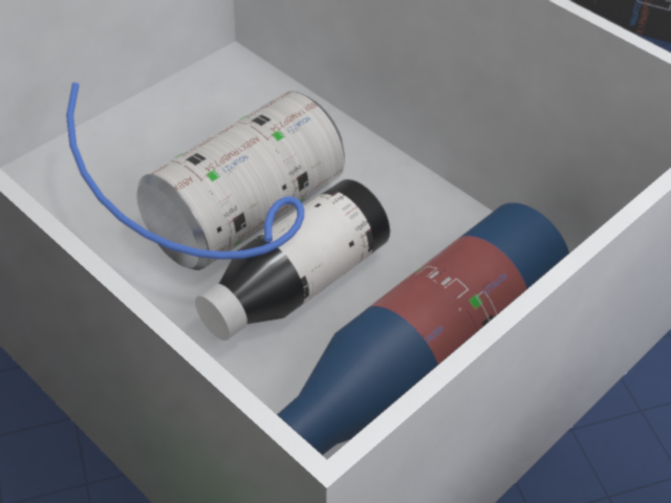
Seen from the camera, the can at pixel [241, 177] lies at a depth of 613 millimetres.
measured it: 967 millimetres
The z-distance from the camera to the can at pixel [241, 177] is 967 millimetres.
